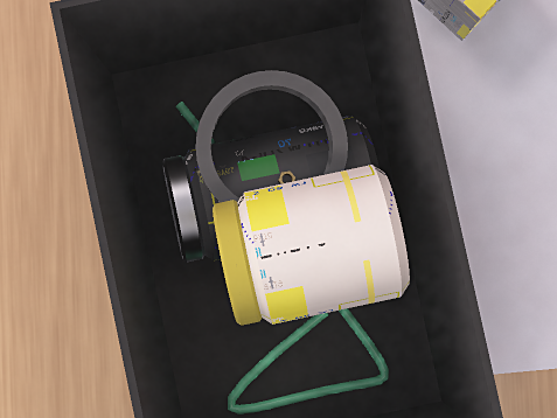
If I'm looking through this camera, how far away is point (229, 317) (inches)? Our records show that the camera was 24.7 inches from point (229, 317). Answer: 24.7 inches
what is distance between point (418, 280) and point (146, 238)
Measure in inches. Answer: approx. 5.9 inches
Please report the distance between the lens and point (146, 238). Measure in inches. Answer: approx. 24.8 inches
